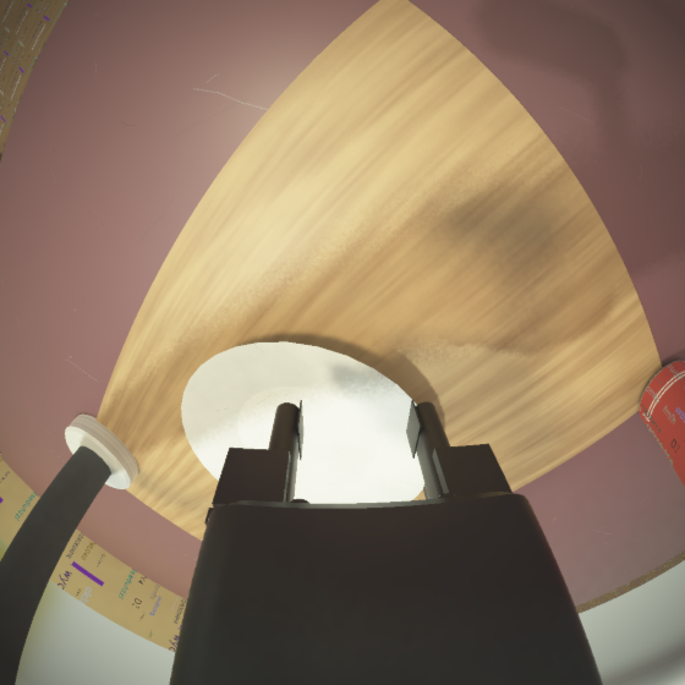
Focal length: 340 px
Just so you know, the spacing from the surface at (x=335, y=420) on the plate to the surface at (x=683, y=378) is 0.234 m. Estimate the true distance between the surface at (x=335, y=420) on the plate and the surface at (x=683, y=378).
0.234 m
